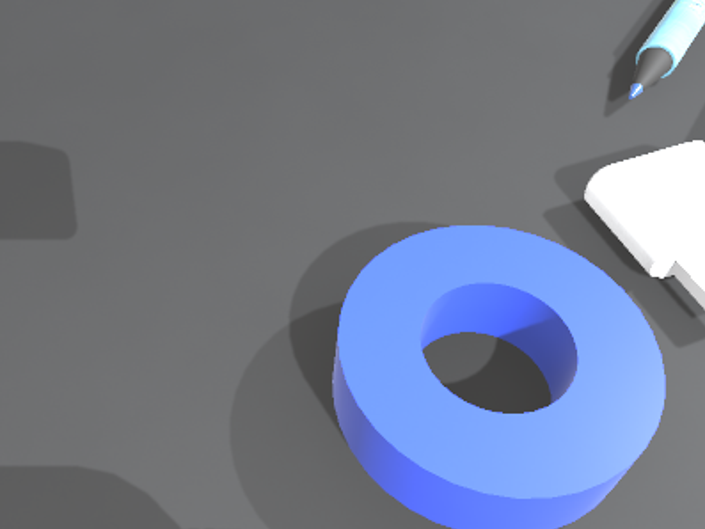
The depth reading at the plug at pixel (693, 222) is 7.8 inches.
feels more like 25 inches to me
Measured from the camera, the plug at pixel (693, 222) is 7.8 inches away.
